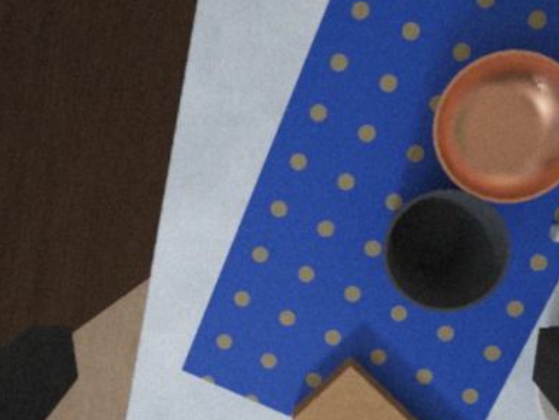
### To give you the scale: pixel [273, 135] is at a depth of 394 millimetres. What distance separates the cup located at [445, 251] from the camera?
The cup located at [445, 251] sits 386 millimetres from the camera.

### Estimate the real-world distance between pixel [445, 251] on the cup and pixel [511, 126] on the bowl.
Going straight from pixel [445, 251] on the cup to pixel [511, 126] on the bowl covers 116 millimetres.

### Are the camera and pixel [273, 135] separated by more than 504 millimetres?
no

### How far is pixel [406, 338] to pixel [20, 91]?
The direct distance between pixel [406, 338] and pixel [20, 91] works out to 546 millimetres.

